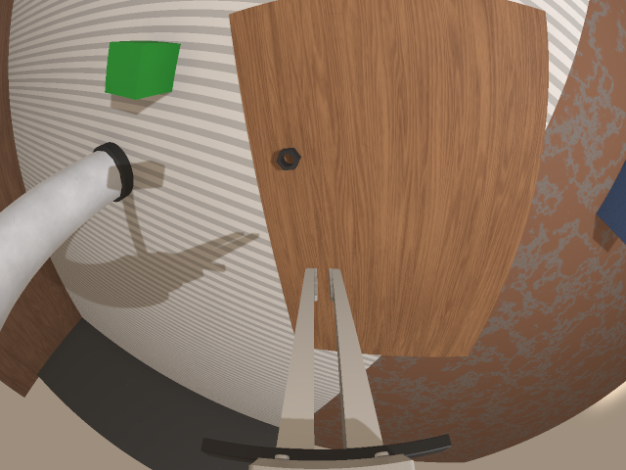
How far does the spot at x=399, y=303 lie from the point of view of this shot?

Along the camera's viewing axis, the spot at x=399, y=303 is 31.7 cm out.

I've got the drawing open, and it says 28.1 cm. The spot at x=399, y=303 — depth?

Relative to the camera, the spot at x=399, y=303 sits at a depth of 28.1 cm.

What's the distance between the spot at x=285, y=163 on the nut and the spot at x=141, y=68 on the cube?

Taking depth into account, the spot at x=285, y=163 on the nut and the spot at x=141, y=68 on the cube are 15.2 cm apart.

